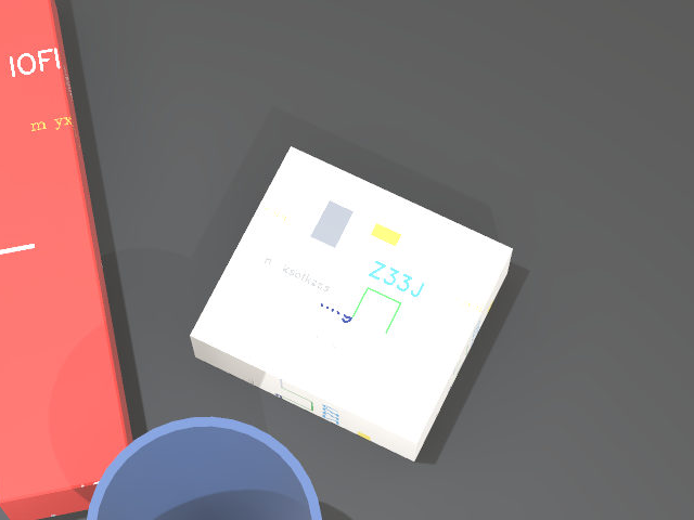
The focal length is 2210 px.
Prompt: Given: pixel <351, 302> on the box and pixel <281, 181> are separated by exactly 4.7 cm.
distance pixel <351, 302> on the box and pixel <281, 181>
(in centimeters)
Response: 4.7

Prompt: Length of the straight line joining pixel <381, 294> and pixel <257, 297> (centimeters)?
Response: 3.9

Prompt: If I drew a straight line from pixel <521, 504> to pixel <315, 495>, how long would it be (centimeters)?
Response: 11.3

